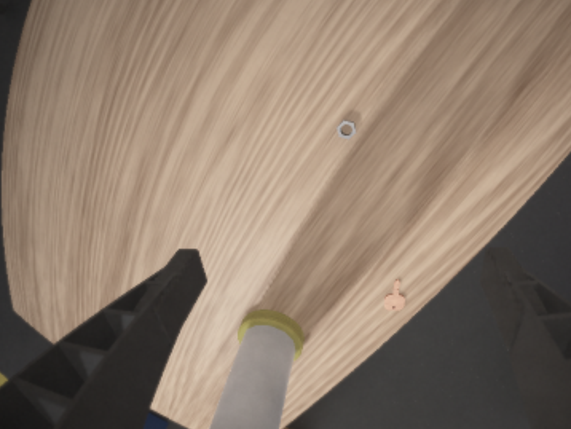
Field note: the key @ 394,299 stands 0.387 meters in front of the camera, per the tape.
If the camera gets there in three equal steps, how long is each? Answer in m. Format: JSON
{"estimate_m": 0.129}
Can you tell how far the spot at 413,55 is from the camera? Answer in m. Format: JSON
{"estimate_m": 0.273}
